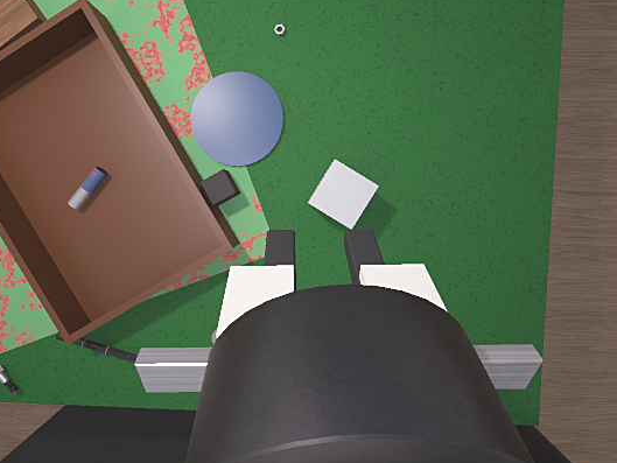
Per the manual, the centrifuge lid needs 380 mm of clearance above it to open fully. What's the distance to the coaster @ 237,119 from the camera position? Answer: 362 mm.
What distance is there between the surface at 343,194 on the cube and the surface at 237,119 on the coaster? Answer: 142 mm.
